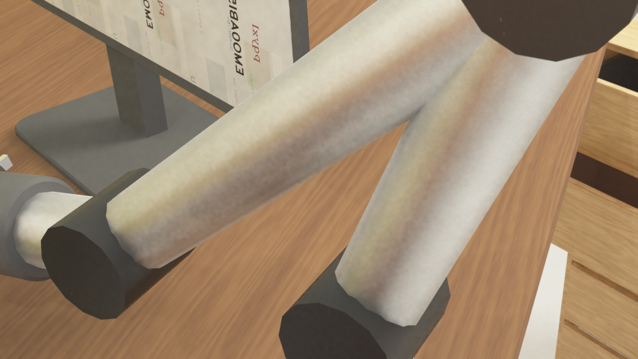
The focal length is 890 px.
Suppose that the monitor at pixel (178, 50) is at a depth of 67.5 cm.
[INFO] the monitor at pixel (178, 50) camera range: 67.5 cm
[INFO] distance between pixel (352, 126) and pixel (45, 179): 24.4 cm
